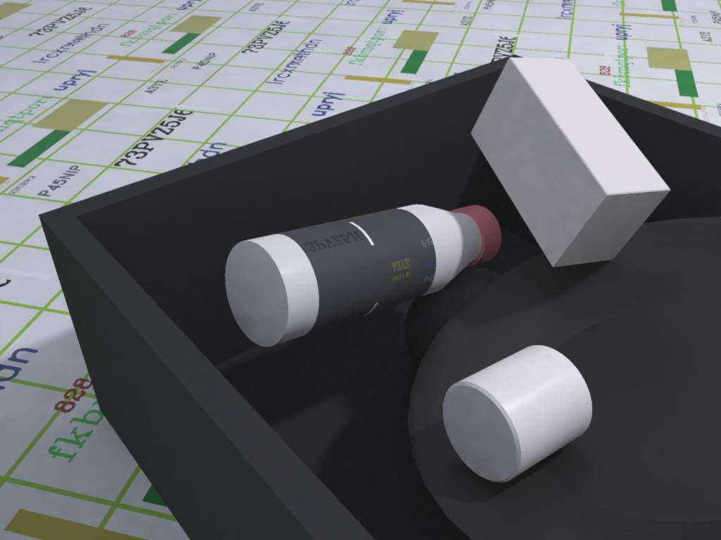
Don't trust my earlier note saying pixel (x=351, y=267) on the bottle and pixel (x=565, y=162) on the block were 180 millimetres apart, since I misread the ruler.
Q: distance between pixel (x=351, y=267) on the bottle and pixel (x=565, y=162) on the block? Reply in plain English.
A straight line from pixel (x=351, y=267) on the bottle to pixel (x=565, y=162) on the block would be 104 millimetres long.
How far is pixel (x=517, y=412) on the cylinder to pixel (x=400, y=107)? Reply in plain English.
As the crow flies, pixel (x=517, y=412) on the cylinder to pixel (x=400, y=107) is 214 millimetres.
